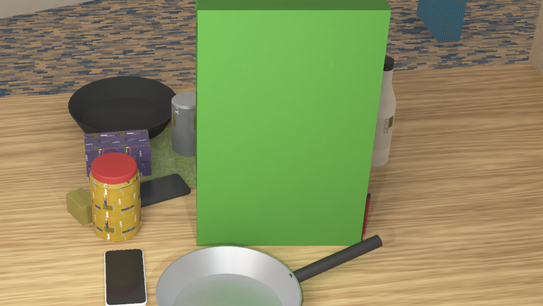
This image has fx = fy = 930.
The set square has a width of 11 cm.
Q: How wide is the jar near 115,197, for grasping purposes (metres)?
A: 0.09 m
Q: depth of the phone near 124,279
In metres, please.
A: 1.6 m
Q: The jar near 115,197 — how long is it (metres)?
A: 0.16 m
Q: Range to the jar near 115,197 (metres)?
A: 1.63 m
